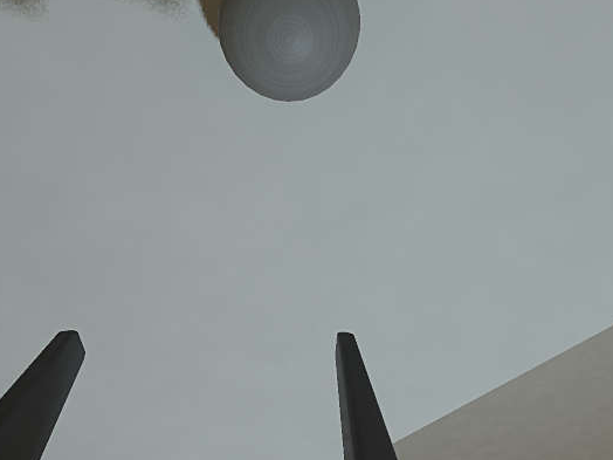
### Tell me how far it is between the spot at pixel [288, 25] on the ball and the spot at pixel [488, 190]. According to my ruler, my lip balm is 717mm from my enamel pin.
187mm.

